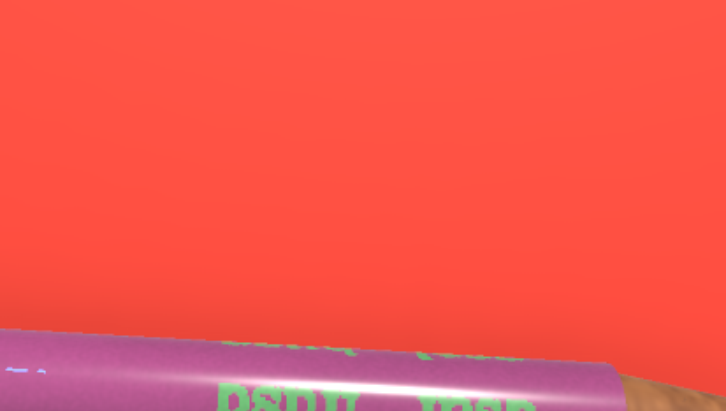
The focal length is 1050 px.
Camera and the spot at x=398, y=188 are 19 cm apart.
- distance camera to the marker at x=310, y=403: 17.9 cm
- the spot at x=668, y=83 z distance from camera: 19 cm
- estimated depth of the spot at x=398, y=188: 19 cm
